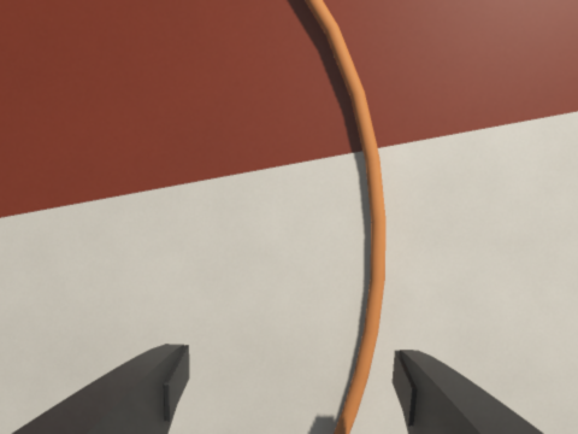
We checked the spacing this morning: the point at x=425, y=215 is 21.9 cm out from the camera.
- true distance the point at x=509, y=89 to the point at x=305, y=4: 12.2 cm
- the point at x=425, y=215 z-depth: 21.9 cm
